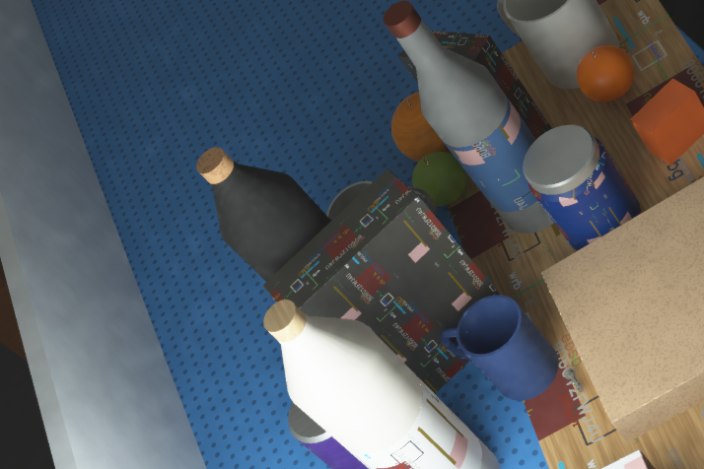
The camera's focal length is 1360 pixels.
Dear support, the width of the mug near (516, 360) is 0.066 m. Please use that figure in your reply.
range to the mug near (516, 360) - 1.279 m.
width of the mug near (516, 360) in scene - 0.066 m.
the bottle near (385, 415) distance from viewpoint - 1.146 m.
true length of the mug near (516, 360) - 0.108 m.
